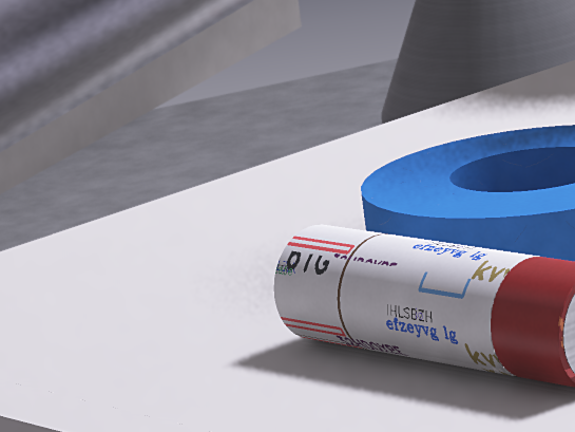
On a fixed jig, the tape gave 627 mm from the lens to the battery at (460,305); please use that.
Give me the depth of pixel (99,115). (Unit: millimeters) About 5810 mm.
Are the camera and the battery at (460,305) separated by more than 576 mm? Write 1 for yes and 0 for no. 1
